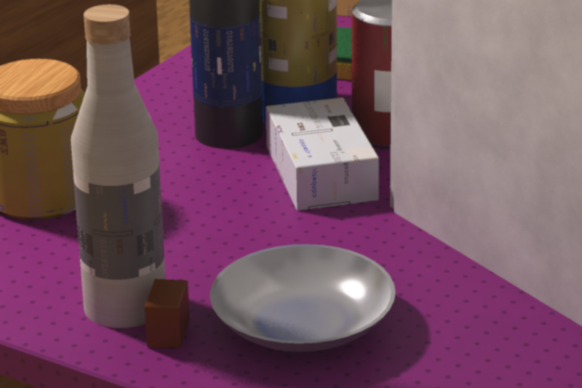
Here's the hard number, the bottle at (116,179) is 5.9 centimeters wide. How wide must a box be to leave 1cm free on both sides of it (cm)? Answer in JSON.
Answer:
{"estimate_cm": 7.9}
